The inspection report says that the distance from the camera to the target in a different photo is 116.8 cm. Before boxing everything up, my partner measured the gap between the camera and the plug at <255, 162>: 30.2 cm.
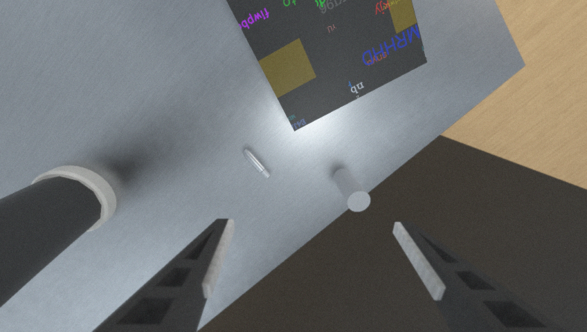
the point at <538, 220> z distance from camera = 40.5 cm
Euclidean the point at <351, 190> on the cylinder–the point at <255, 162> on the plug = 12.4 cm
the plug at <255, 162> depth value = 30.2 cm
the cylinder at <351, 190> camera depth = 27 cm
